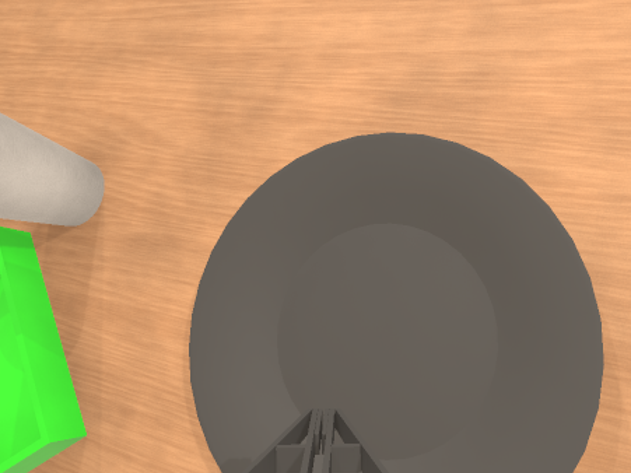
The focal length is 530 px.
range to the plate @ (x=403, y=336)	268 mm
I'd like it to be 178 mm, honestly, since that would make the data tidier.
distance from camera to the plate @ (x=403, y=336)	268 mm
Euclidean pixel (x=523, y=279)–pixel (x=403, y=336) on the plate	66 mm
